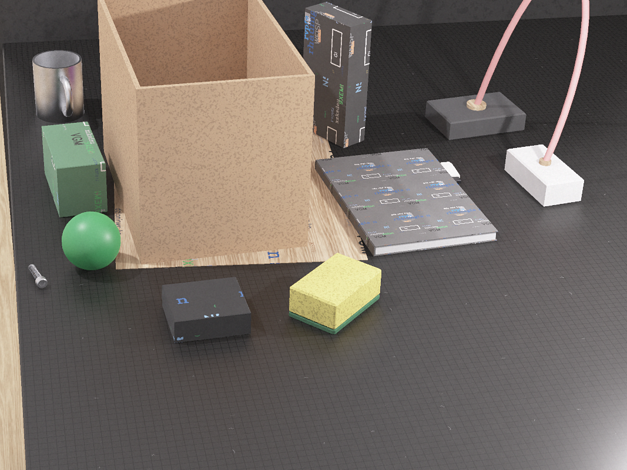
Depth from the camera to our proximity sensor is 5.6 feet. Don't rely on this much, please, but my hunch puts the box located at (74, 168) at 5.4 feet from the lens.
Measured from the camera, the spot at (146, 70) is 5.7 feet away.
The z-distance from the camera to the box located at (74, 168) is 5.2 feet.
